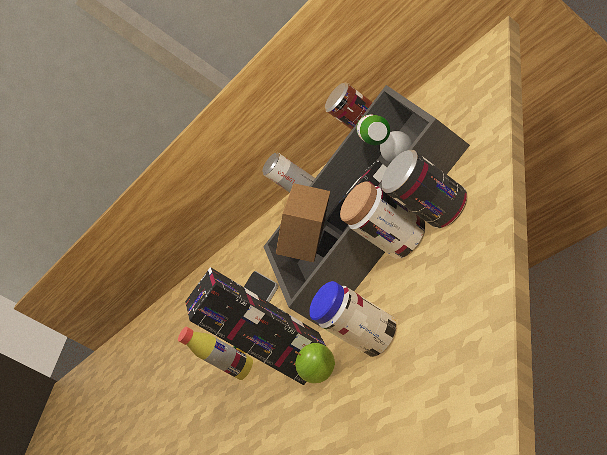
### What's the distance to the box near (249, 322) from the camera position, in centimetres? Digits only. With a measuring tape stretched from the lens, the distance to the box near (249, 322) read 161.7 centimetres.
161.7

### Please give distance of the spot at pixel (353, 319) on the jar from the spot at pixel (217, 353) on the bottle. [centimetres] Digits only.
54.3

